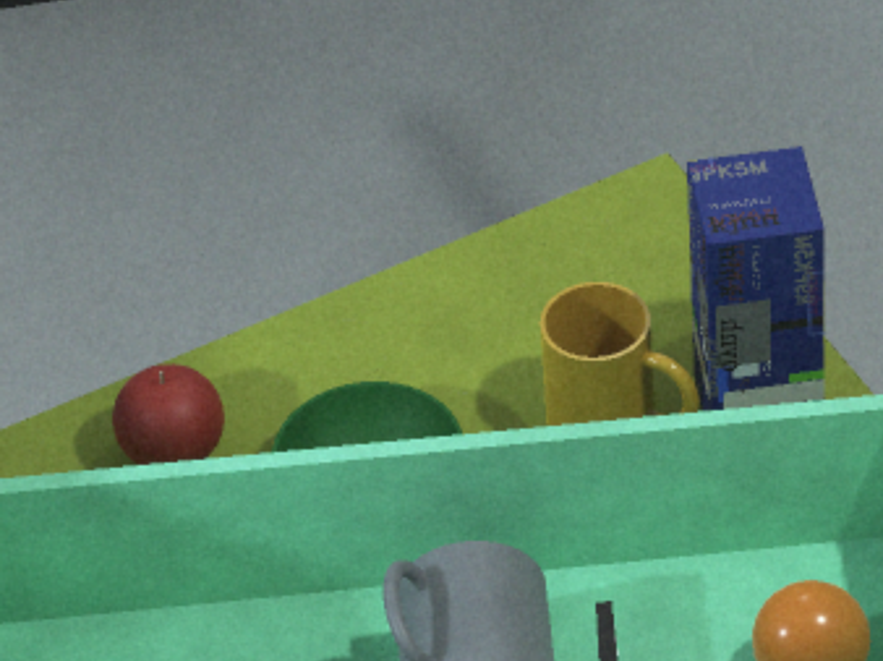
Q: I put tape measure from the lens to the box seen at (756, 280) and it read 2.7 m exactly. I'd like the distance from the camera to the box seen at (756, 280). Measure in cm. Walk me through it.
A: Depth = 270.0 cm (as stated)
No estimate is needed, so the answer is 270.0 cm.
